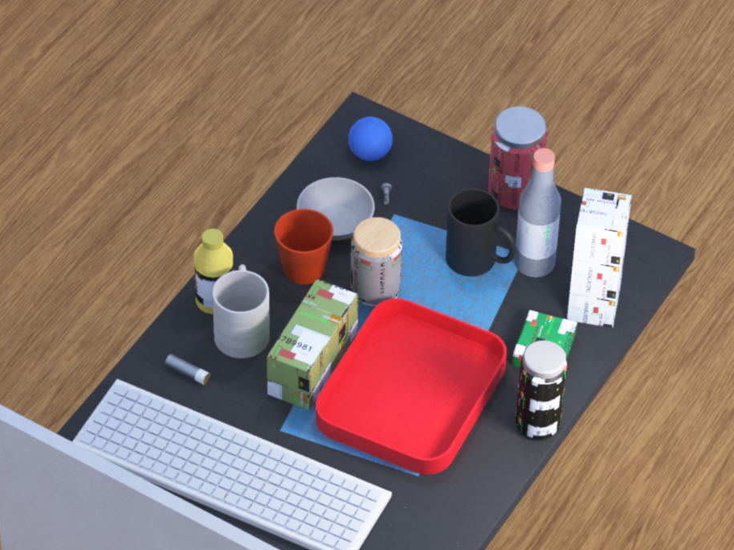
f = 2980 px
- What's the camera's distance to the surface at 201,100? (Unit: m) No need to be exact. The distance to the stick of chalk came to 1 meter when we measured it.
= 5.6
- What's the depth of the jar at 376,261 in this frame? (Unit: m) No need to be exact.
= 4.3
